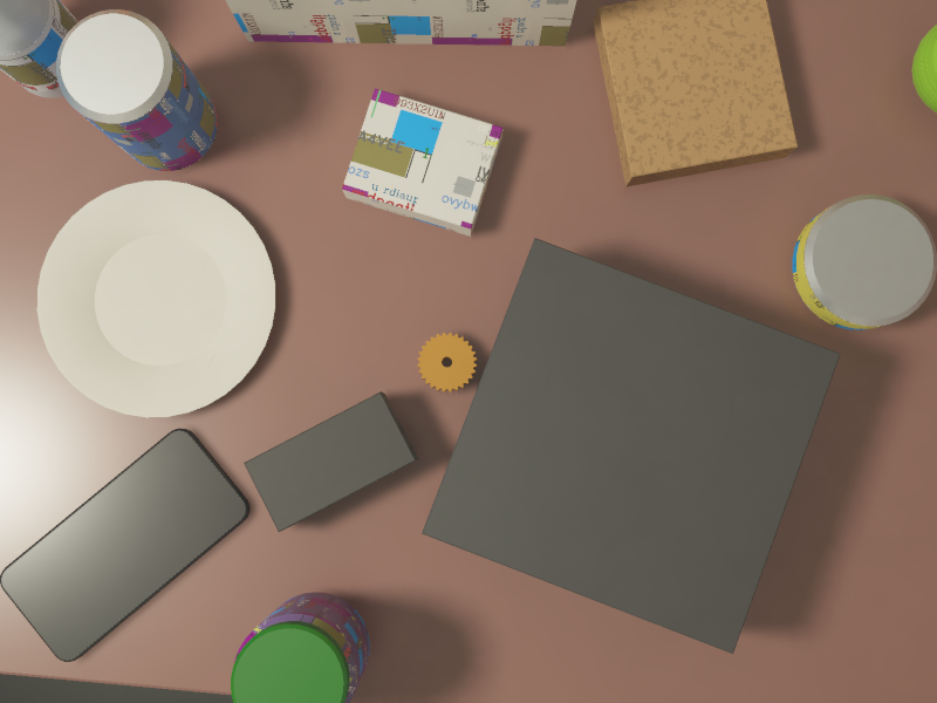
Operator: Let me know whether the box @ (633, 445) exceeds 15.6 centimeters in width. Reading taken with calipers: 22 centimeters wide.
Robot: yes
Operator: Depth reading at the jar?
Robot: The camera is 70 centimeters from the jar.
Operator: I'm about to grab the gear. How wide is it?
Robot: 3.9 centimeters wide.
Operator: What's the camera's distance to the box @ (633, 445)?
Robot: The depth is 74.5 centimeters.
